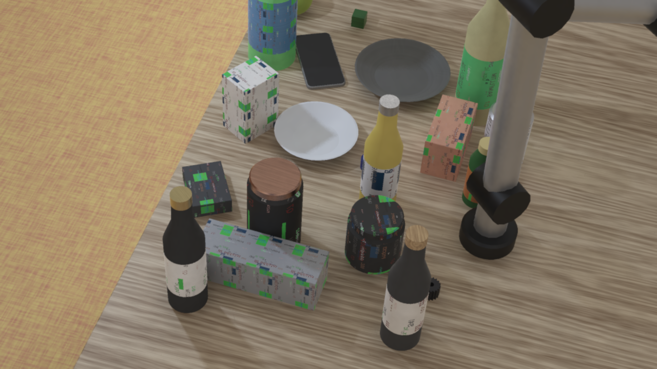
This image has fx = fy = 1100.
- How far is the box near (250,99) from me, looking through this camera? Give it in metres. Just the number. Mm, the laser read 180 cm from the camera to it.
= 1.8
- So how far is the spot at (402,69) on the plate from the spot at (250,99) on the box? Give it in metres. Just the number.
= 0.35
